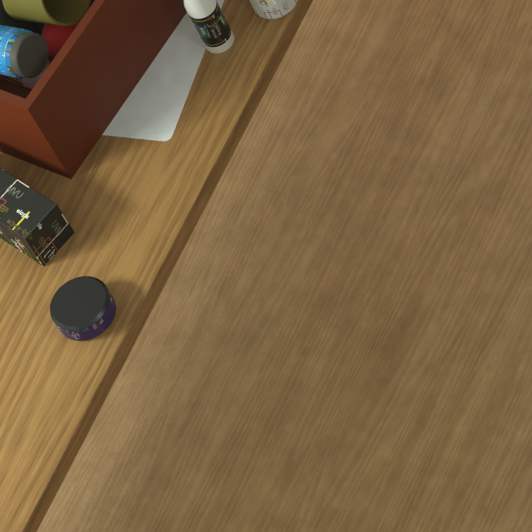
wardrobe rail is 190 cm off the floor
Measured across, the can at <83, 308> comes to 8 cm.
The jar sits 401 cm from the camera.
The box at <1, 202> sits 402 cm from the camera.
